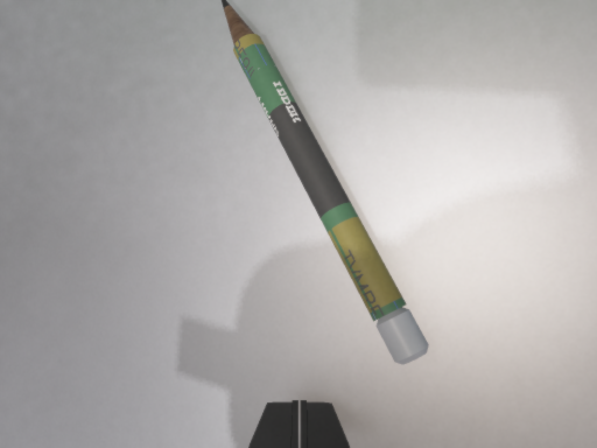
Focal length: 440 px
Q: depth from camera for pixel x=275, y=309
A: about 0.099 m
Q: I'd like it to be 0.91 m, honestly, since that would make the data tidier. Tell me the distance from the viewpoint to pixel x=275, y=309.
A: about 0.099 m
